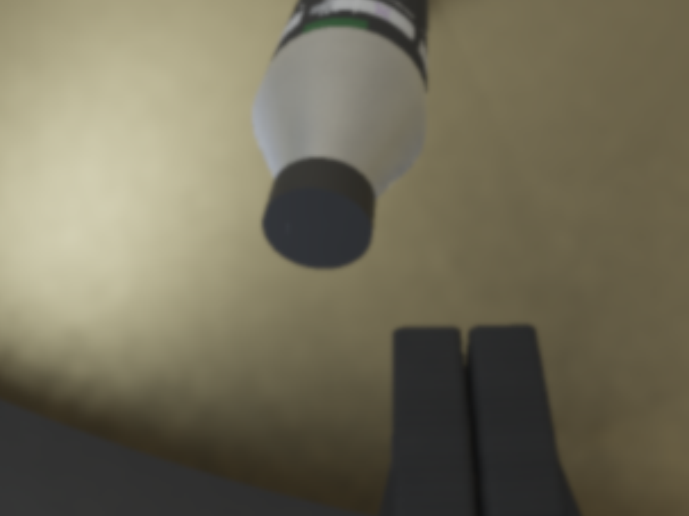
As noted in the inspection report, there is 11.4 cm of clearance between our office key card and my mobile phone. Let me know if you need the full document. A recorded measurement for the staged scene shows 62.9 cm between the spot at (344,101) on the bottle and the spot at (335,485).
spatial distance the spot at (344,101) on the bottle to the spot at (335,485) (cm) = 62.9
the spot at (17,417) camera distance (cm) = 69.9
